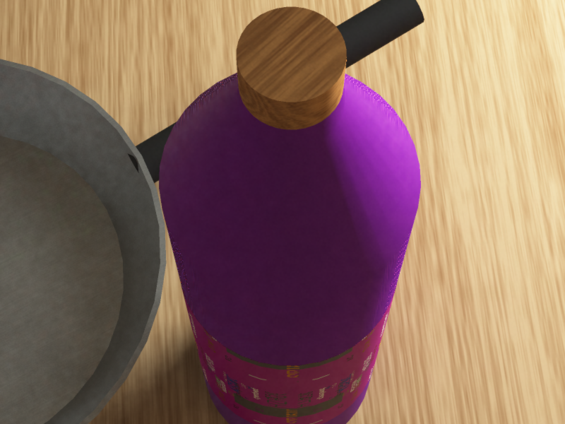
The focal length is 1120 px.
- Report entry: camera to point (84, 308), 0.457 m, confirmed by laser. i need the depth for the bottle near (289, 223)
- 0.259 m
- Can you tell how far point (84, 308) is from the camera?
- 0.457 m
